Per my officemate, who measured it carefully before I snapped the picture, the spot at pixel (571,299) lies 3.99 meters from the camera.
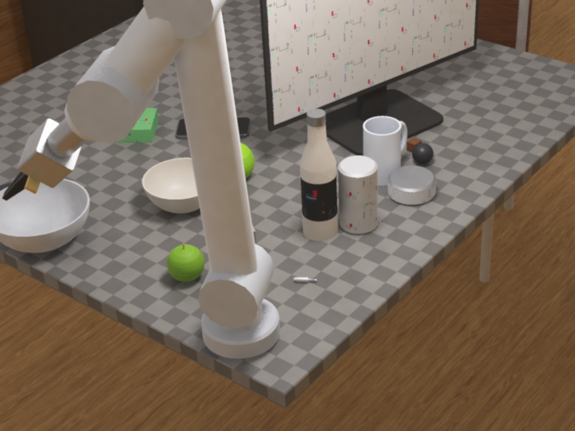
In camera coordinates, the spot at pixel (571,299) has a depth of 3.99 meters.
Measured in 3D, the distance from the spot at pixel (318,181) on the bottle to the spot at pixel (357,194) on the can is 0.09 meters.
